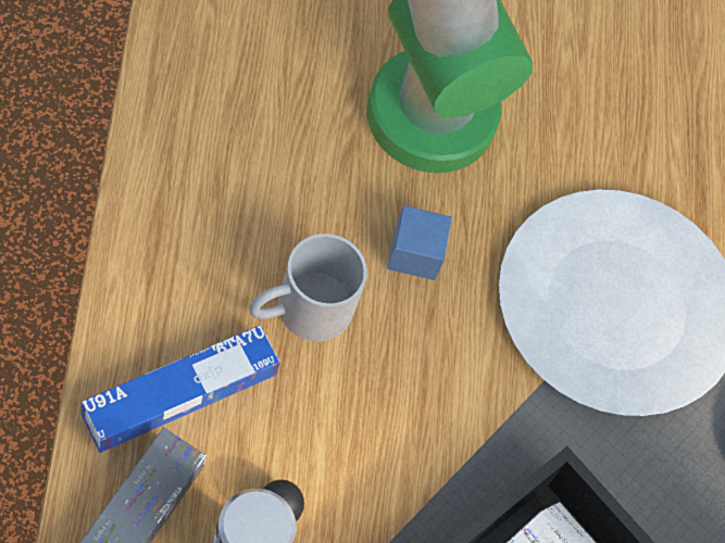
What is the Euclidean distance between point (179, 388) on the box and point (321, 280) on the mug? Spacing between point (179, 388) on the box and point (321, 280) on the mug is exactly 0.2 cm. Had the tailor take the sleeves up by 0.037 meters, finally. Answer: About 0.2 meters, going by the photo. Is 0.2 cm a typo?
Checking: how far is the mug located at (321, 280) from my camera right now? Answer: approximately 1.7 meters
